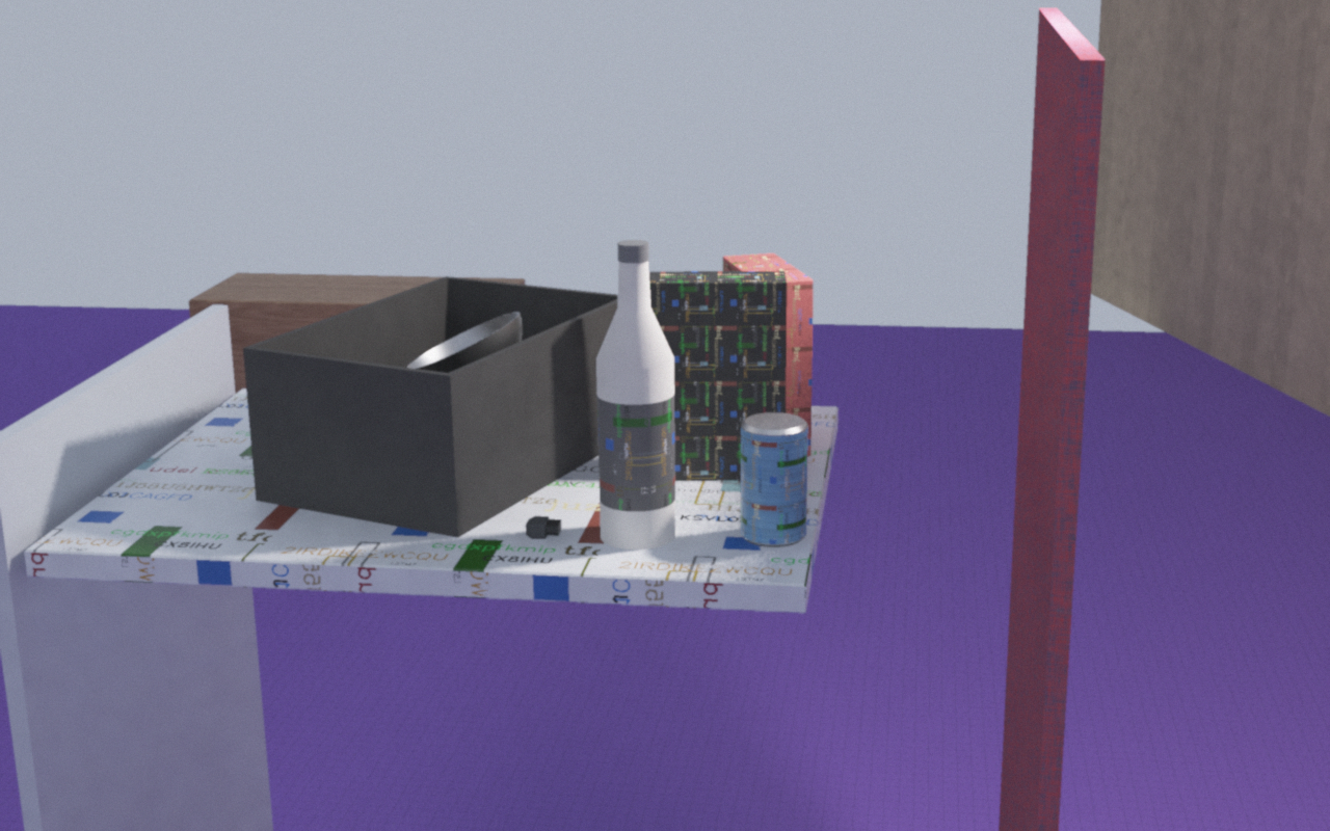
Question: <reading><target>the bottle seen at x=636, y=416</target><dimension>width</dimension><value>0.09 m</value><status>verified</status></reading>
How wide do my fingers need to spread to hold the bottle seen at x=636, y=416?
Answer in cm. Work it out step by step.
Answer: Physical span = 9.0 cm (from the question)
There's nothing to calculate: the width is 9.0 cm.
